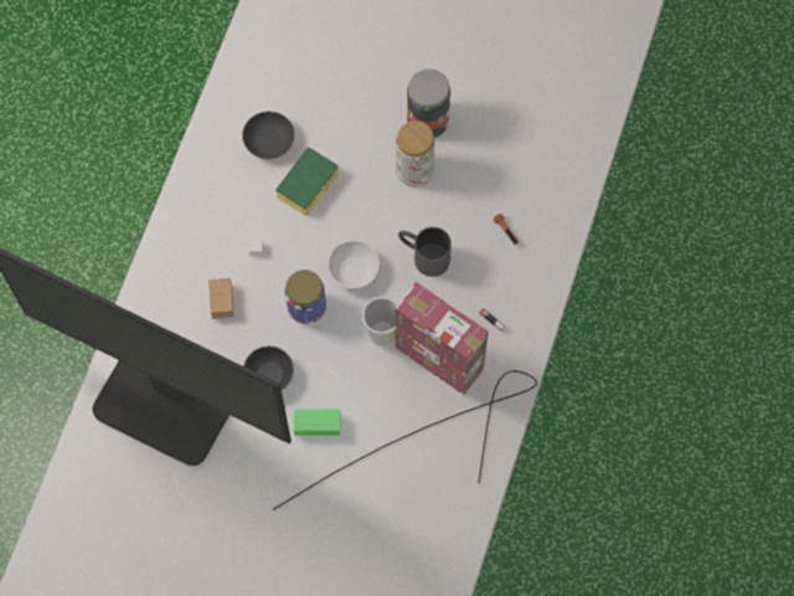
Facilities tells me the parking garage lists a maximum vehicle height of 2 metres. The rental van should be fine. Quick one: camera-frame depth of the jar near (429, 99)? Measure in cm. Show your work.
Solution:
Physical size: about 7.4 cm
Edges: (407, 103), (449, 103)
Apparent size = 449 - 407 = 42 px
Focal length: about 1840 px
Distance = focal length * physical size / apparent size = 1840 * 7.4 / 42 = 324.2 cm
